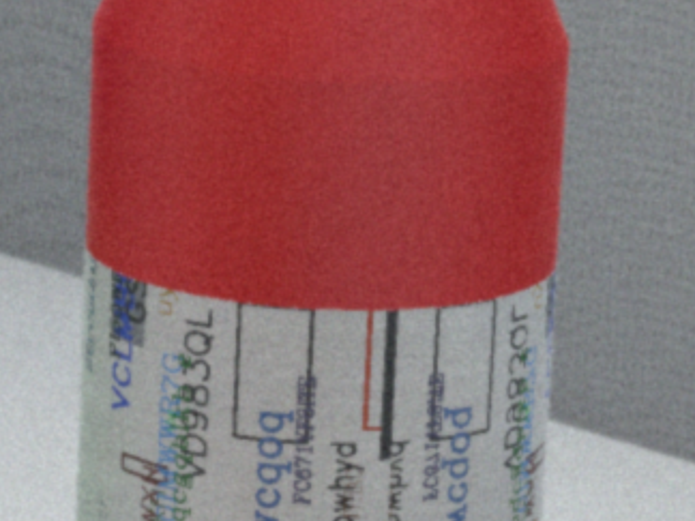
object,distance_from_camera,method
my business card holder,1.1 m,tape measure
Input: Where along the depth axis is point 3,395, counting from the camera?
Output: It's about 3.807 m away.
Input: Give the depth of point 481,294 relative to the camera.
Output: Looks like 0.69 m.
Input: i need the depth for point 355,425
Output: The camera is 0.686 m from point 355,425.
